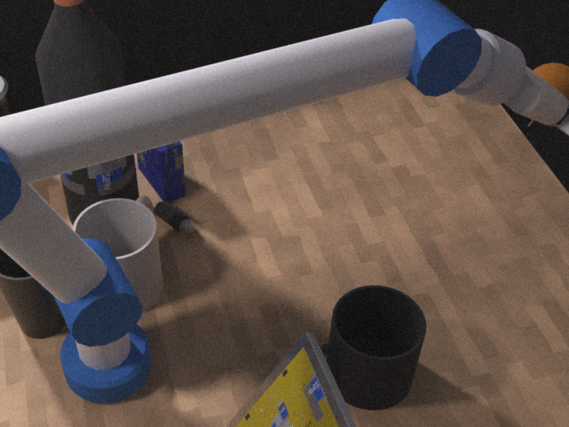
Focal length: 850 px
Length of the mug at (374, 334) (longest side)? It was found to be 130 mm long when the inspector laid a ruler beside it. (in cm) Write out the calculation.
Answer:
Physical span = 13.0 cm, as given
Answer: 13.0 cm
